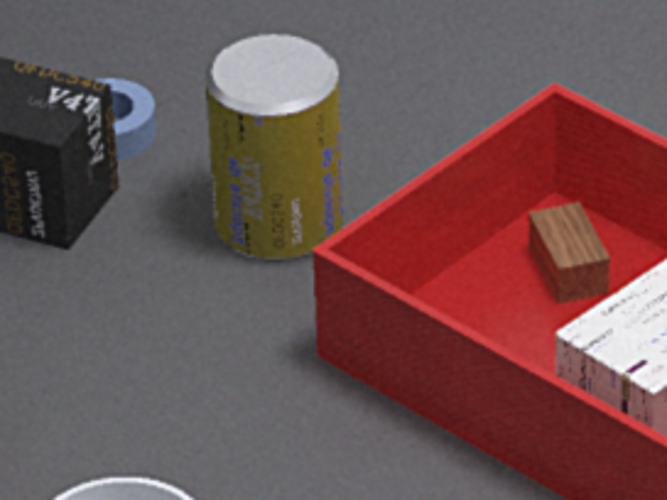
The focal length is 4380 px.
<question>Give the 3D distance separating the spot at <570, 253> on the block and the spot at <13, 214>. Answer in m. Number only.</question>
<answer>0.32</answer>
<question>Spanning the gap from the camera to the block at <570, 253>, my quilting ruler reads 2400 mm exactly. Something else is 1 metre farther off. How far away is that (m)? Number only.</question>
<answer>3.4</answer>
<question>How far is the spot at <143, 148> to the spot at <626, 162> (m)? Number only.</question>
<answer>0.29</answer>
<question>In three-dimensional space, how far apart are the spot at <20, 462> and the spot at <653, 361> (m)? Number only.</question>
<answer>0.34</answer>
